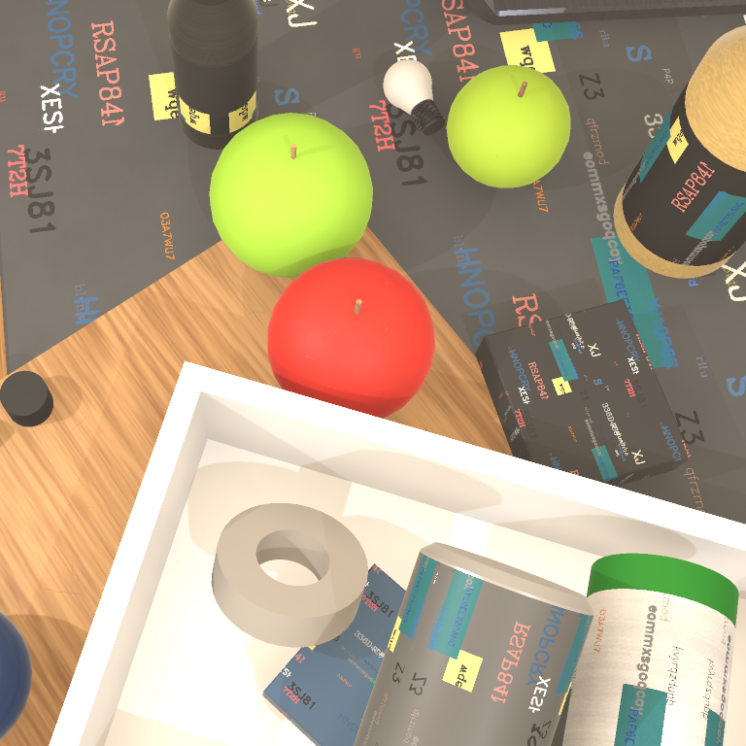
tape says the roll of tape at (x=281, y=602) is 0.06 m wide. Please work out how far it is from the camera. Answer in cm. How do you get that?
True size ≈ 6.0 cm (given)
Opposite edges: (215, 556), (361, 593)
Apparent size = √((361 − 215)² + (593 − 556)²) = 151 px
Focal length ≈ 1120 px
Distance from the camera = focal length × true size ÷ apparent size = 1120 × 6.0 ÷ 151 = 44.5 cm
